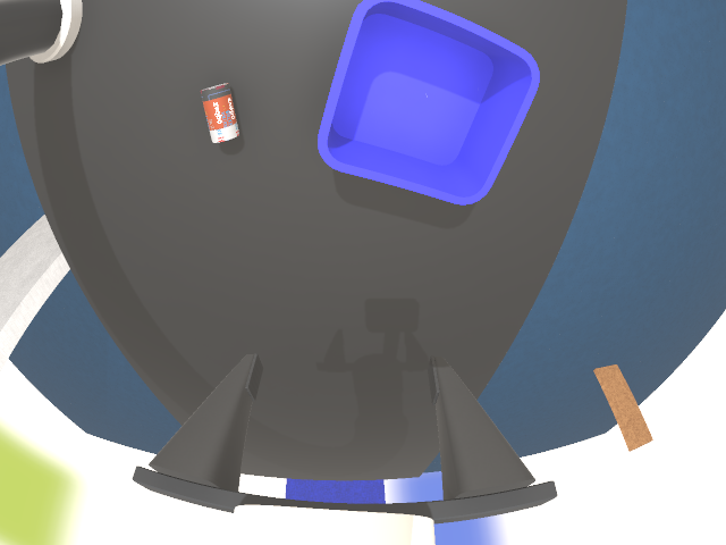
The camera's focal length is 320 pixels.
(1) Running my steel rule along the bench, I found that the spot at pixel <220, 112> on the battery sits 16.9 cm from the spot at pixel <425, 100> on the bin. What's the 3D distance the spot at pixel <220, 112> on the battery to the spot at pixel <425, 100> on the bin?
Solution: It comes to 16.9 cm.
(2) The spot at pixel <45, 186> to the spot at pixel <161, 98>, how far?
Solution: It comes to 22.5 cm.
